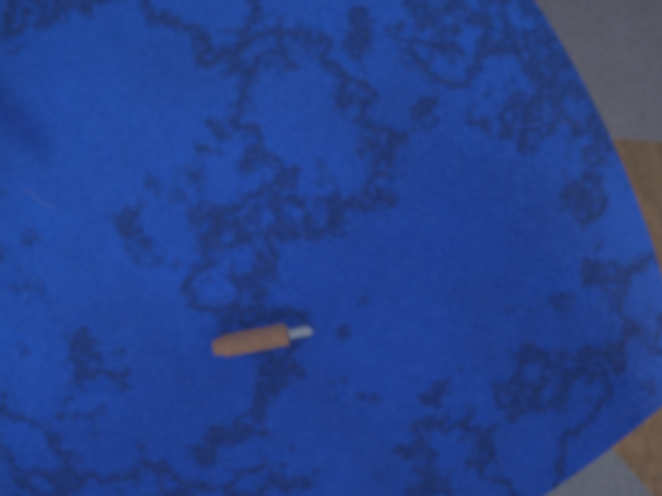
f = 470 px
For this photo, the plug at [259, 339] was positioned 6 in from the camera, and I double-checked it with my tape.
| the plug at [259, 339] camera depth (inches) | 6 |
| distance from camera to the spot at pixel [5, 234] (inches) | 6 |
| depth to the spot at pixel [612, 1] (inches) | 14 |
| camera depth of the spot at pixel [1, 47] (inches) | 5 |
